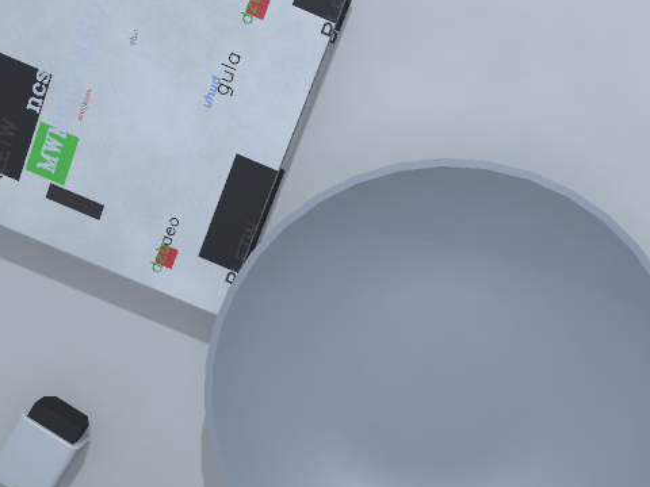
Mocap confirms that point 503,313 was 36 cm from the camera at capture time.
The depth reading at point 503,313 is 36 cm.
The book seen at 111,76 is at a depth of 35.2 cm.
